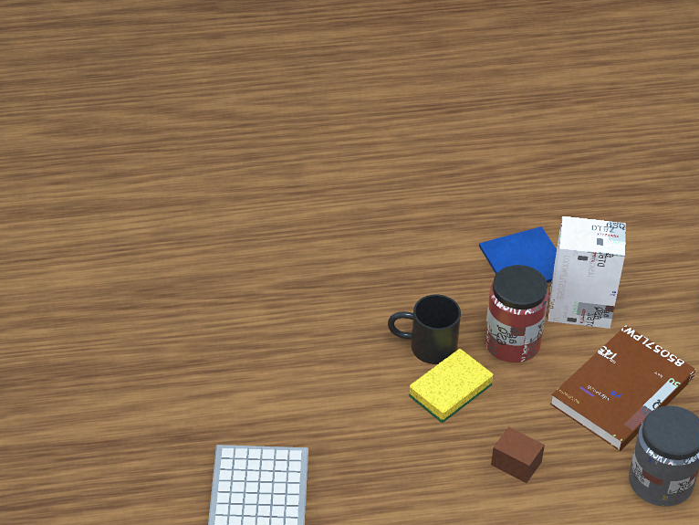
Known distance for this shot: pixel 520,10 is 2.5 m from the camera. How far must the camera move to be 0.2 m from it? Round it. 2.3 m
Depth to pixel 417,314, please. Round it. 2 m
